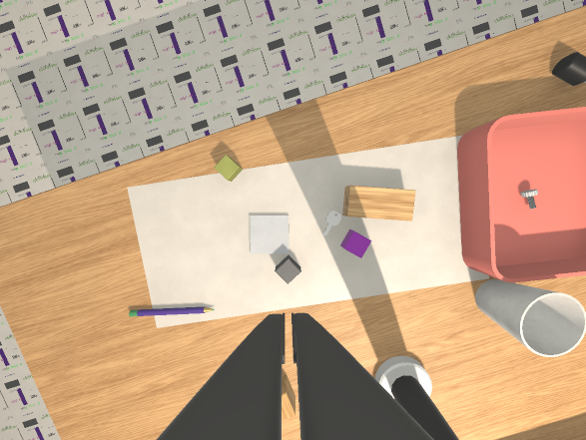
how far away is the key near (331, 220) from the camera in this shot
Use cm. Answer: I'd estimate 39.6 centimeters.
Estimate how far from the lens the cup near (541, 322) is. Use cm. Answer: I'd estimate 35.7 centimeters.
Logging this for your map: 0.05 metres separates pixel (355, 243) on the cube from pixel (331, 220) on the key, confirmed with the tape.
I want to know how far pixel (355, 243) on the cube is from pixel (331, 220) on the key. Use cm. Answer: Using the given value, 5 centimeters.
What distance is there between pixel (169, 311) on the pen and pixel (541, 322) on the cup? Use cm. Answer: Straight line: 53 centimeters.
